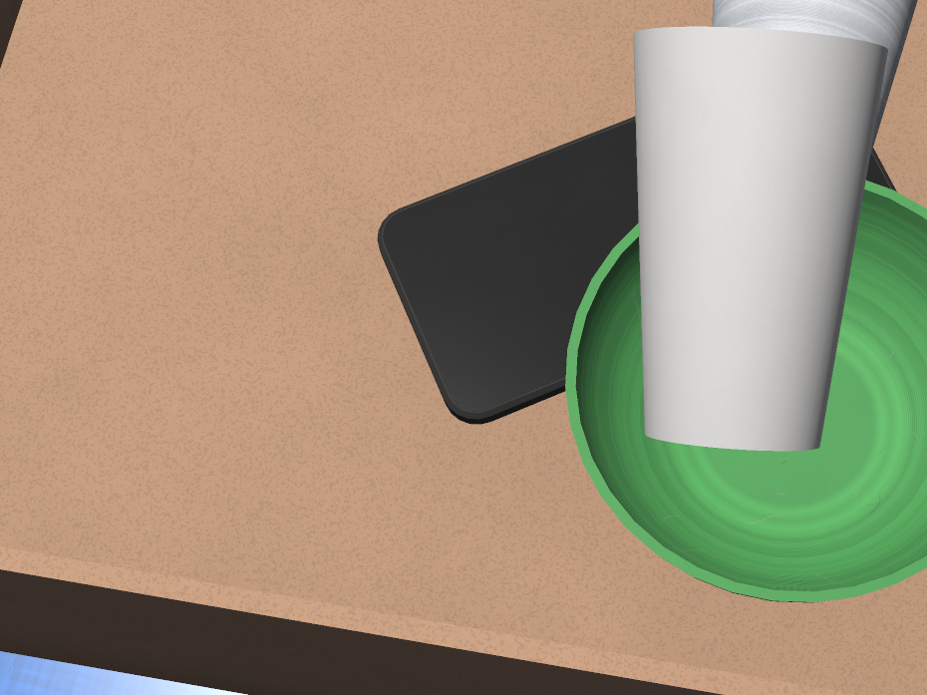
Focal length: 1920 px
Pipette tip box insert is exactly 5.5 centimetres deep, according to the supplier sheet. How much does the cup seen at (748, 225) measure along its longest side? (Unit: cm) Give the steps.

Distance: about 49.9 cm
Endpoints: (735, 449), (761, 29)
Span in the image = sqrt((761 - 735)^2 + (449 - 29)^2) = 421 px
Physical span = distance * span in the image / focal length = 49.9 * 421 / 1920 = 10.9 cm
